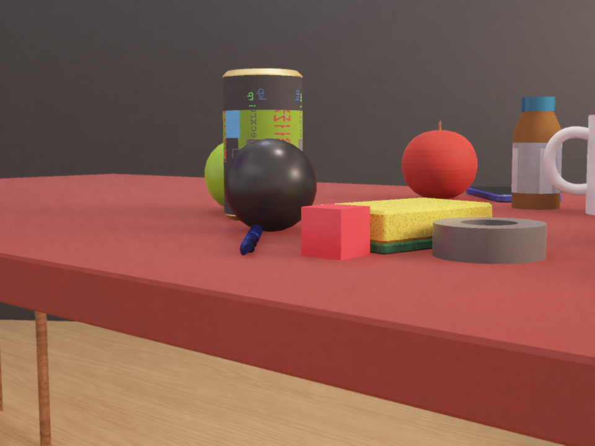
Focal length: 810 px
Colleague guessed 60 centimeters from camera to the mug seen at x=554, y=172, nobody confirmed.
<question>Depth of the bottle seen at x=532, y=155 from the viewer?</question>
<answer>75 centimeters</answer>
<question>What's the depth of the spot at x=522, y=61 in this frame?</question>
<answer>326 centimeters</answer>
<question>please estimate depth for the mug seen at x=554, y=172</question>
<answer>72 centimeters</answer>
